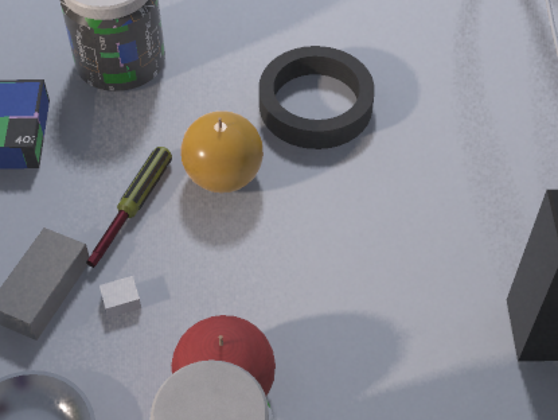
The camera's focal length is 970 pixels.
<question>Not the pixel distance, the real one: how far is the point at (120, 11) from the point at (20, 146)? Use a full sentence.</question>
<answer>As the crow flies, the point at (120, 11) to the point at (20, 146) is 13.9 cm.</answer>
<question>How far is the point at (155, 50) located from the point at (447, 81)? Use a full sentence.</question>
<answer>The straight-line distance between the point at (155, 50) and the point at (447, 81) is 26.7 cm.</answer>
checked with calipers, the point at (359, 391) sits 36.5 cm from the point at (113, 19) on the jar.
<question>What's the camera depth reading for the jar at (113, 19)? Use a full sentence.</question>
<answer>The range from the camera to the jar at (113, 19) is 80.9 cm.</answer>
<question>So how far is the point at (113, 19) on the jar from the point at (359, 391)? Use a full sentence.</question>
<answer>A string stretched from the point at (113, 19) on the jar to the point at (359, 391) would measure 36.5 cm.</answer>
